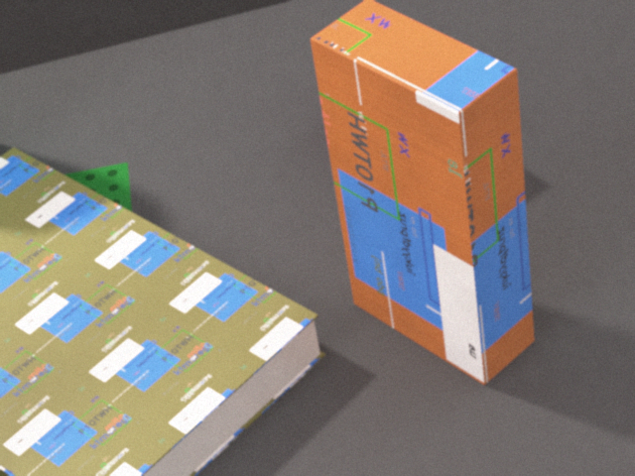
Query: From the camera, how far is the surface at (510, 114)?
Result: 730 millimetres
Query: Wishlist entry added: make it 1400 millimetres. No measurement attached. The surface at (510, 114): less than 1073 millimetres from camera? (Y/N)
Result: Y
